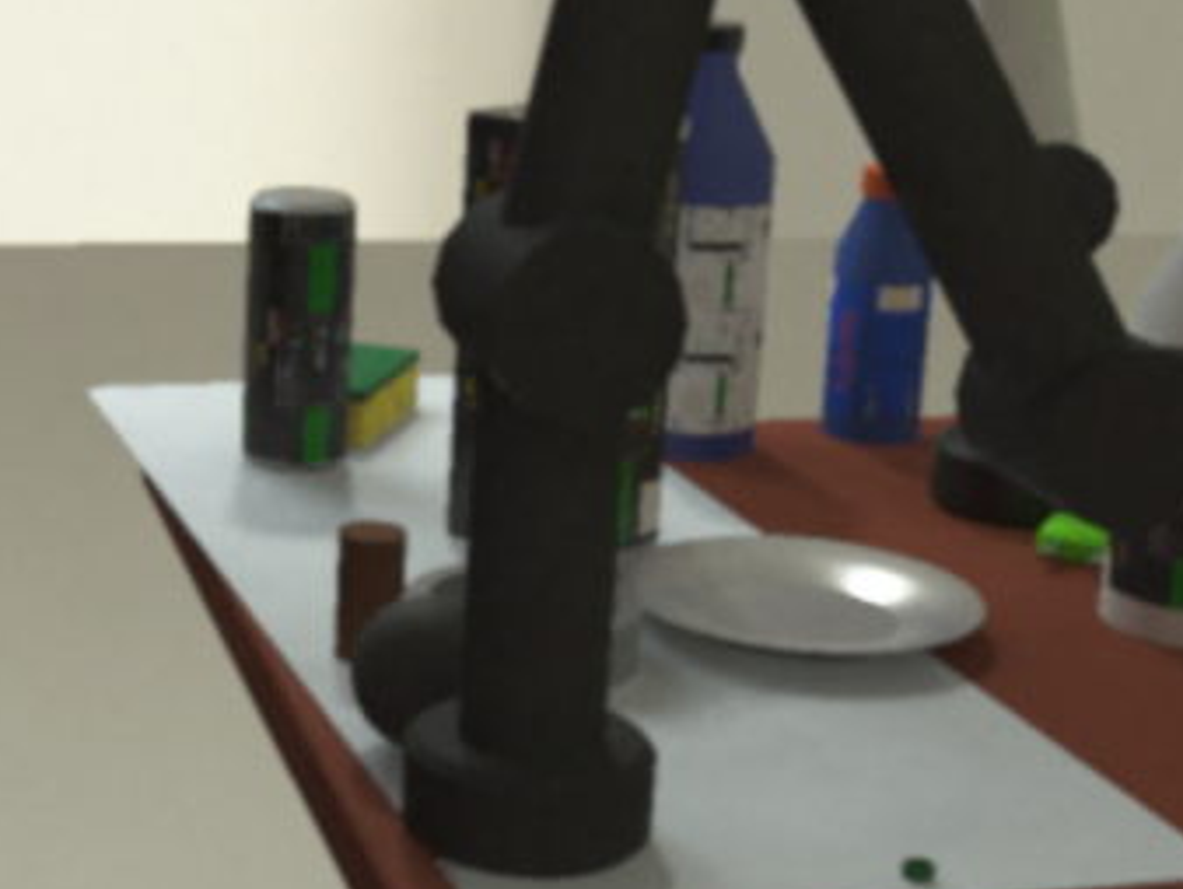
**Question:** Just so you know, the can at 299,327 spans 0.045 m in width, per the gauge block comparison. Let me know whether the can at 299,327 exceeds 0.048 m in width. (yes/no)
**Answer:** No.

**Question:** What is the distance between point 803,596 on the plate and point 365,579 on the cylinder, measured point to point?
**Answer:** 0.189 m.

